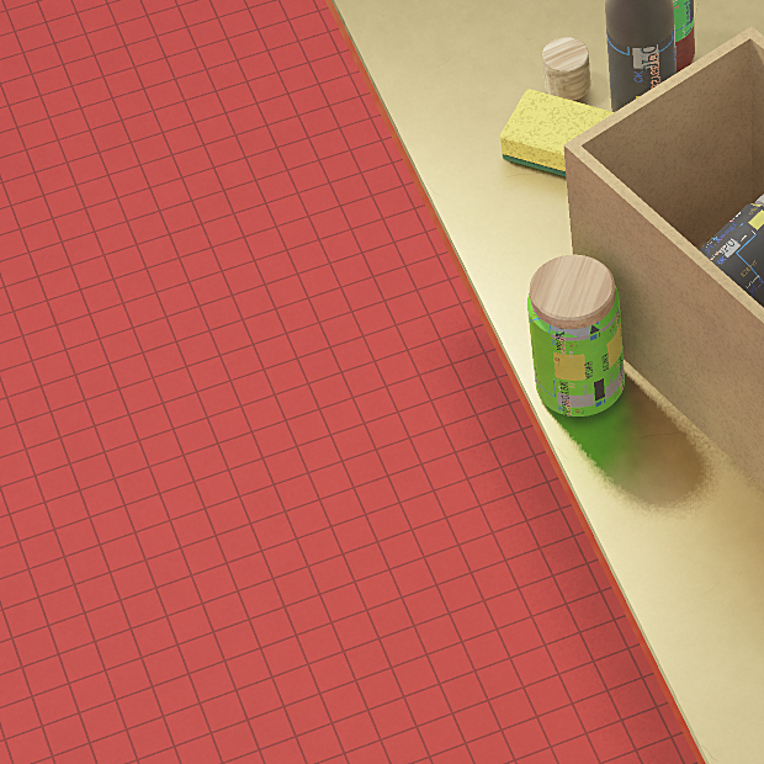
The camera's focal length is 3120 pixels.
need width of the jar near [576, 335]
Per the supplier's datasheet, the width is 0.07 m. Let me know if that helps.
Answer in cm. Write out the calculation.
Actual span = 7.0 cm (as stated)
No estimate is needed, so the answer is 7.0 cm.
